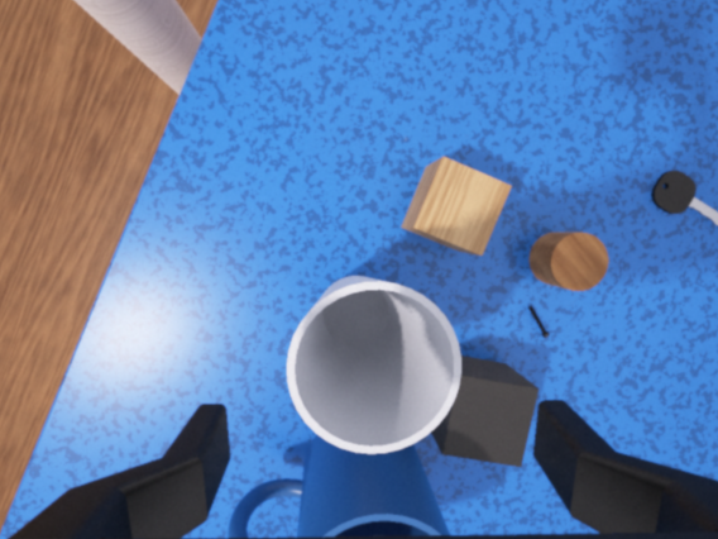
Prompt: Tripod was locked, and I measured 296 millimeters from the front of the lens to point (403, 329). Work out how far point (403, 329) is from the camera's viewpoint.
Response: 296 millimeters

